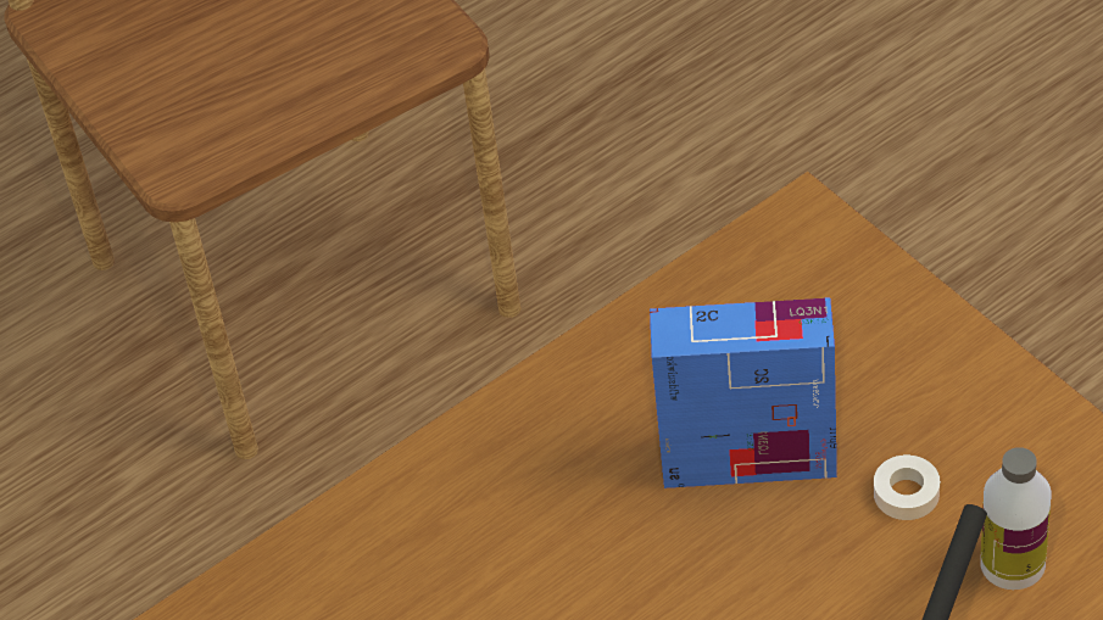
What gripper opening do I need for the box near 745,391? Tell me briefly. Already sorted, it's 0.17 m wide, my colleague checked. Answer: It's 0.17 m.
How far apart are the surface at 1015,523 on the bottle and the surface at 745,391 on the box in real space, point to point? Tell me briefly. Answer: I get 0.29 m.
